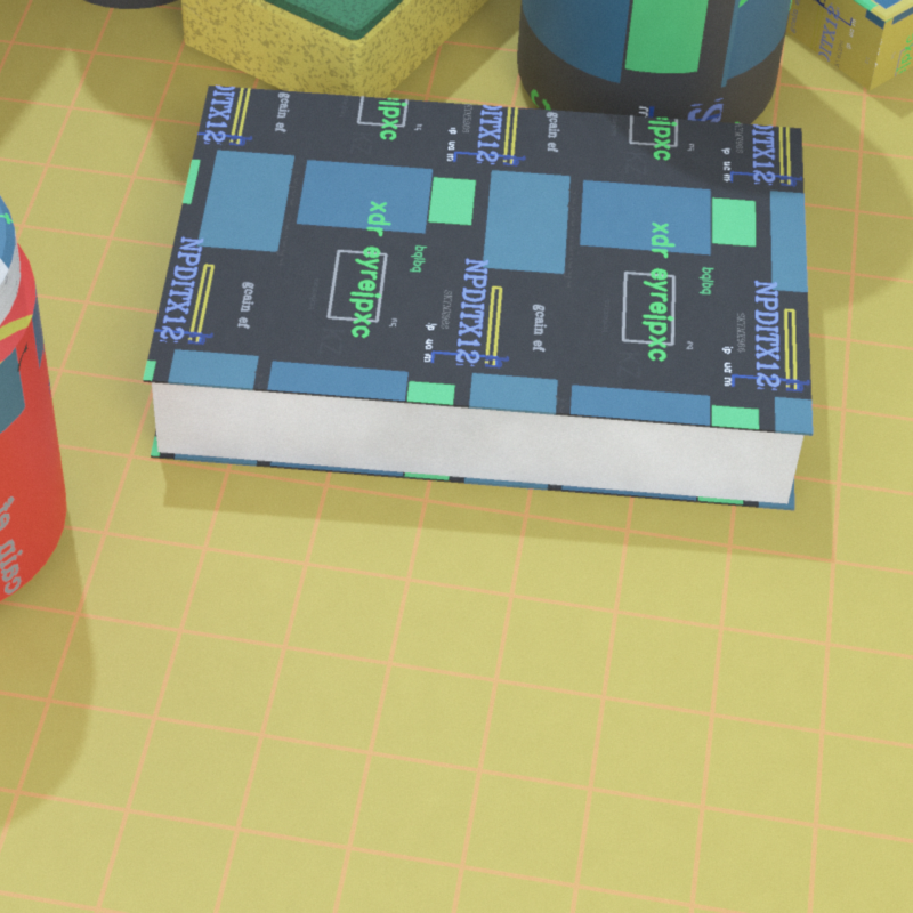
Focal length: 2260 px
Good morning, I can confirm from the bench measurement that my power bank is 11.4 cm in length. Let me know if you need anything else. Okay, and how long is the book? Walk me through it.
Distance ≈ 63.4 cm
Endpoints: (168, 267), (808, 320)
Apparent size = sqrt((808 - 168)^2 + (320 - 267)^2) = 642 px
Real size = distance * apparent size / focal length = 63.4 * 642 / 2260 = 18.0 cm
